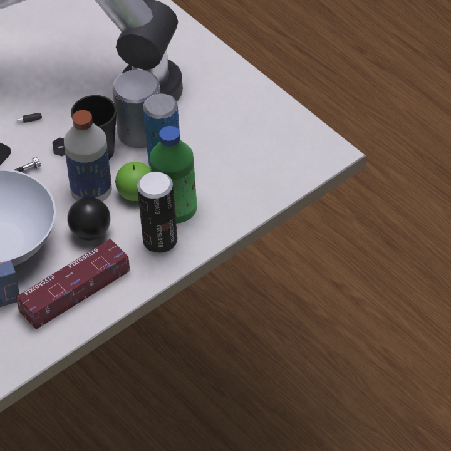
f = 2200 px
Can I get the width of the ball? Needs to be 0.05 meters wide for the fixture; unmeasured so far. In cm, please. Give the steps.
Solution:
Distance from the camera ≈ 334.4 cm
Opposite edges: (69, 228), (108, 209)
Apparent span = √((108 − 69)² + (228 − 209)²) = 43 px
Physical span = distance from the camera × apparent span / focal length = 334.4 × 43 / 2200 = 6.5 cm
